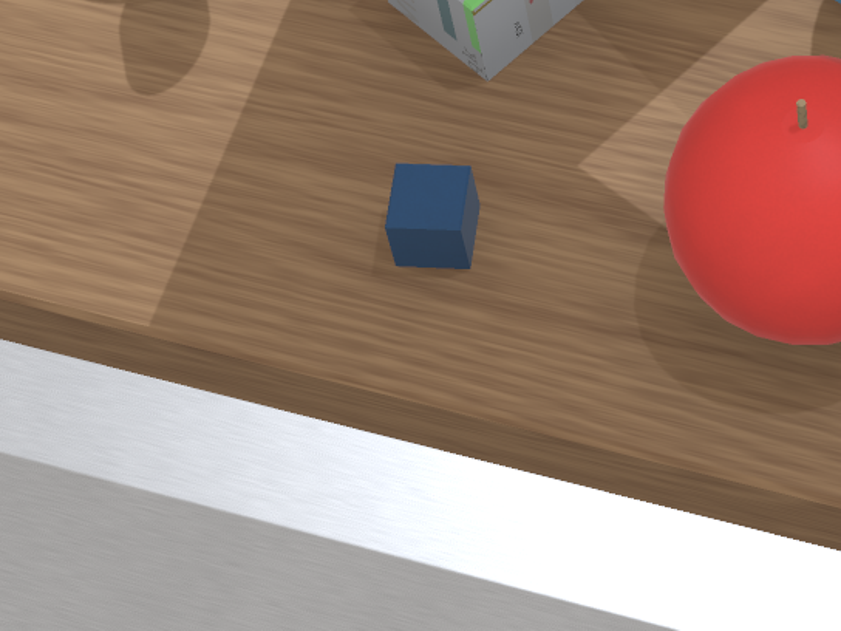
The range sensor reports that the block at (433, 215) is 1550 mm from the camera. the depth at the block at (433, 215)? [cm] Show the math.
Depth = 155.0 cm (given)
There's nothing to calculate: the depth is 155.0 cm.
